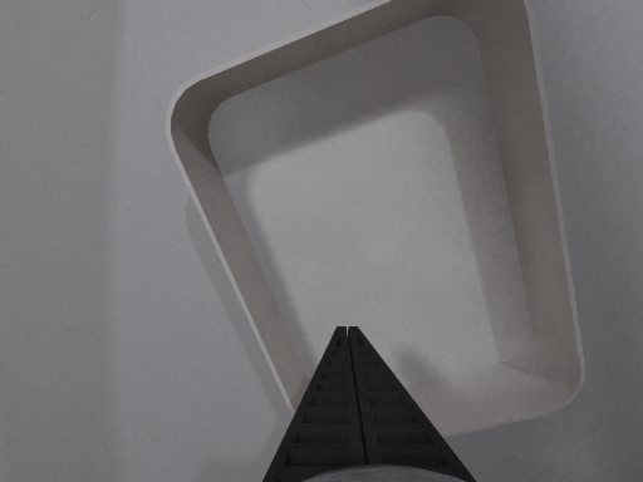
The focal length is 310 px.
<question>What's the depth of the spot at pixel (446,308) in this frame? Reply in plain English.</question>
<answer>The range from the camera to the spot at pixel (446,308) is 222 millimetres.</answer>
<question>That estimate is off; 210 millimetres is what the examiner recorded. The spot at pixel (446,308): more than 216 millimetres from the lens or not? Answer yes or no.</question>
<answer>No</answer>
